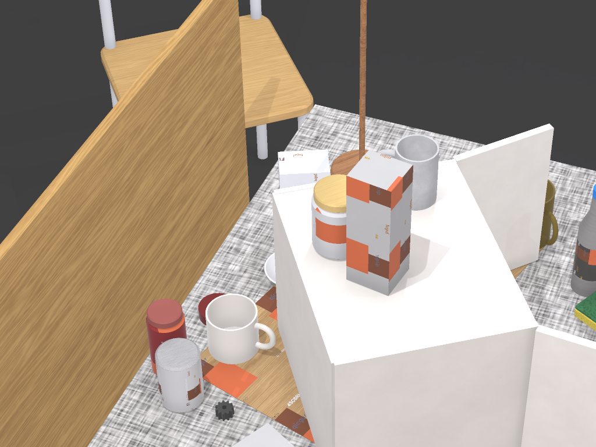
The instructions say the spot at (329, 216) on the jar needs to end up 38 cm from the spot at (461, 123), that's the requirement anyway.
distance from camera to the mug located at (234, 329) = 258 cm
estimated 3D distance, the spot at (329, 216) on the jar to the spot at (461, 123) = 201 cm
